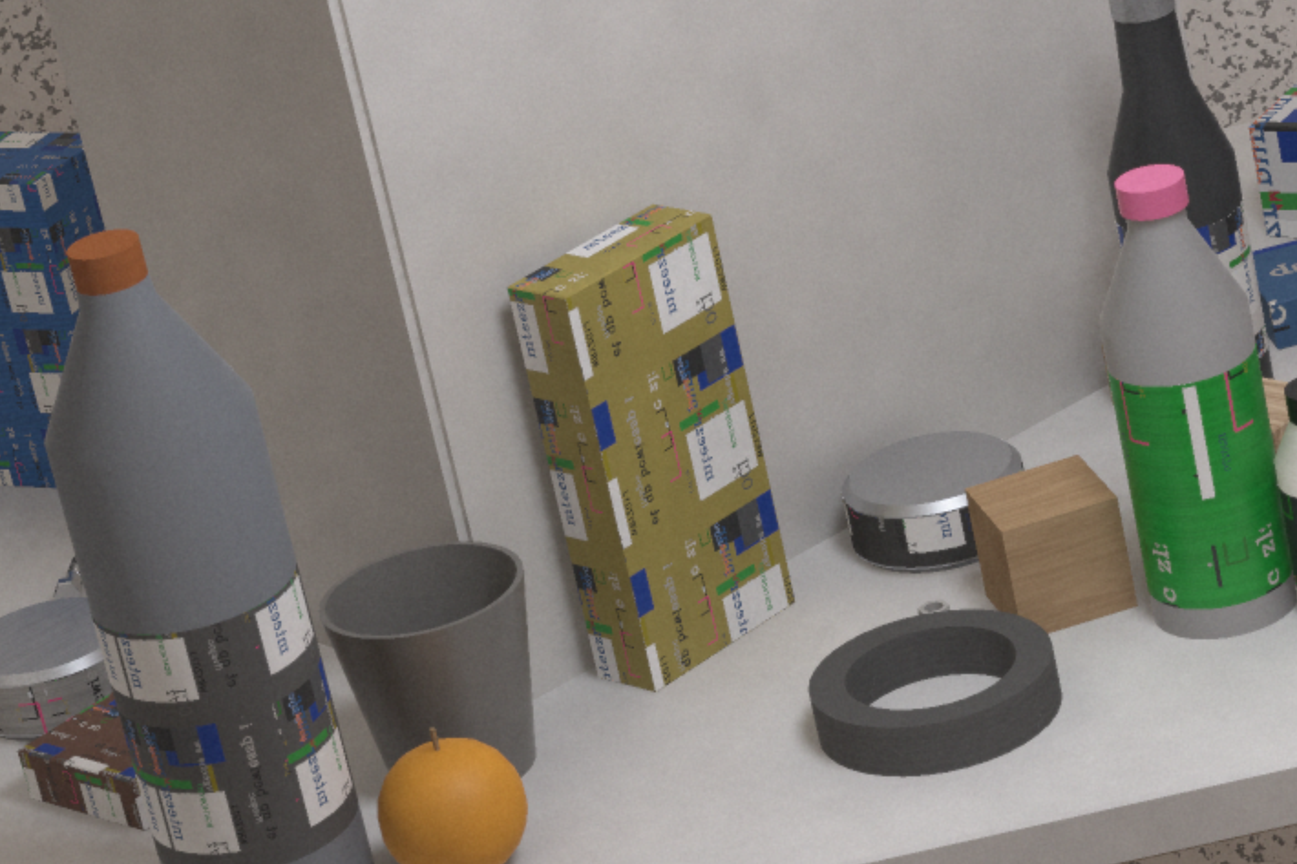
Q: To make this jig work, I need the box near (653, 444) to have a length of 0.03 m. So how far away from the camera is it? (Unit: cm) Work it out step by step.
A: Real size ≈ 20.2 cm
Endpoints: (604, 233), (705, 660)
Size in pixels = sqrt((705 - 604)^2 + (660 - 233)^2) = 439 px
Focal length ≈ 5530 px
Depth = focal length * real size / size in pixels = 5530 * 20.2 / 439 = 254.5 cm
